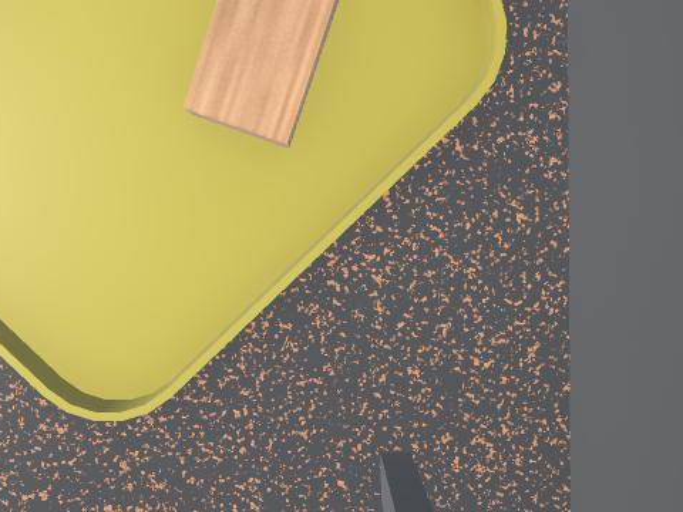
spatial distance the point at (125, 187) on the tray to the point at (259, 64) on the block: 6 cm
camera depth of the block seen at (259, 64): 16 cm
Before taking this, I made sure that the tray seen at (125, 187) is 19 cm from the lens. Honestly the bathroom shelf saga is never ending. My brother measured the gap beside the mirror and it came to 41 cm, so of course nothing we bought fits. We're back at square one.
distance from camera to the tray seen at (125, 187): 19 cm
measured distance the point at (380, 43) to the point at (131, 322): 12 cm
